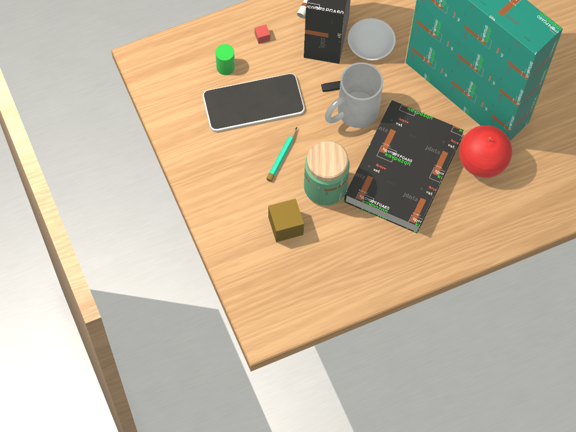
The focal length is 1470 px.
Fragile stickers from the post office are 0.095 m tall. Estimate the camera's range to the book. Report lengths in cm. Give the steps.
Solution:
Real span ≈ 12.9 cm
Opposite edges: (367, 148), (440, 183)
Span in the image = √((440 - 367)² + (183 - 148)²) = 81 px
Depth = focal length × real span / span in the image = 1470 × 12.9 / 81 = 234.1 cm
